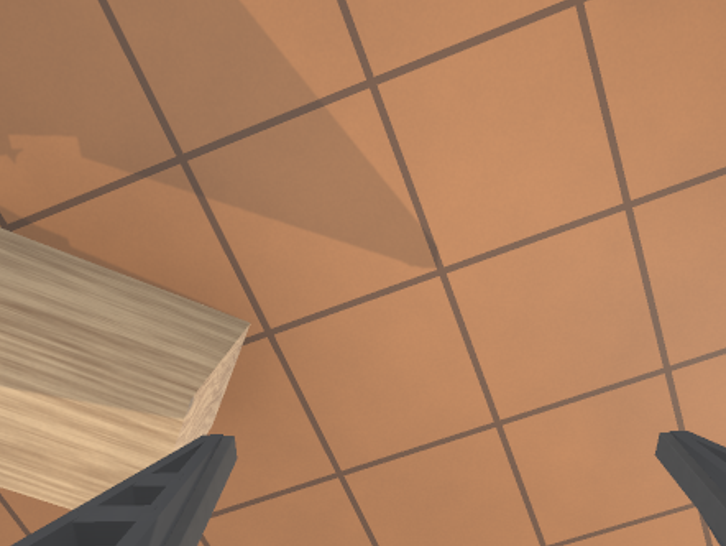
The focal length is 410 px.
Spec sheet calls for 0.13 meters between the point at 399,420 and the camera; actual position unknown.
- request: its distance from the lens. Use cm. around 11.3 cm
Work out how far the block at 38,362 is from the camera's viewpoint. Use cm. around 7.9 cm
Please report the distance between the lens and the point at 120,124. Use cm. around 9.3 cm
